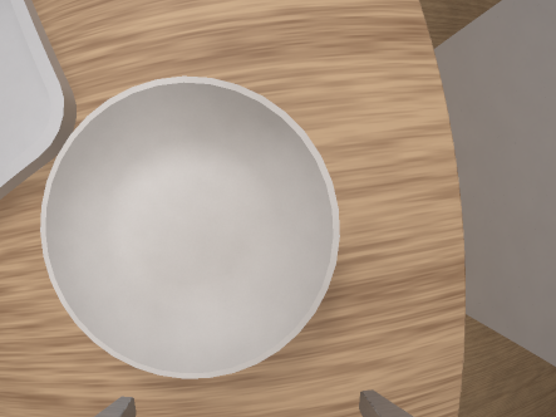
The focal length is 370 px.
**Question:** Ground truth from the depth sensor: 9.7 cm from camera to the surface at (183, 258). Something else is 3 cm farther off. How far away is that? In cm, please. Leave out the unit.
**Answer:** 12.7

